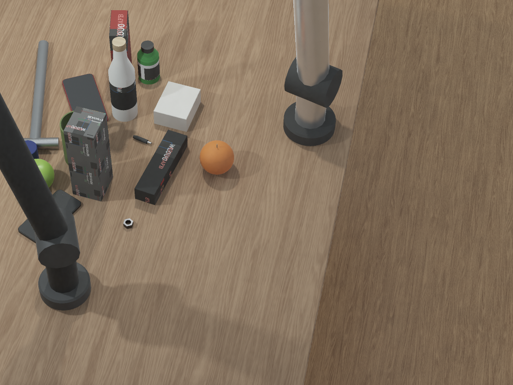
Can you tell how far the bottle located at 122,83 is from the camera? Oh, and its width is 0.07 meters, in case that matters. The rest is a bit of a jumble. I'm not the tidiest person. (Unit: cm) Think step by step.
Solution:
True size = 7.0 cm, as given
Edges: (109, 80), (135, 78)
Size in pixels = √((135 - 109)² + (80 - 78)²) = 26 px
Focal length ≈ 1190 px
Distance from the camera = focal length × true size / size in pixels = 1190 × 7.0 / 26 = 320.4 cm
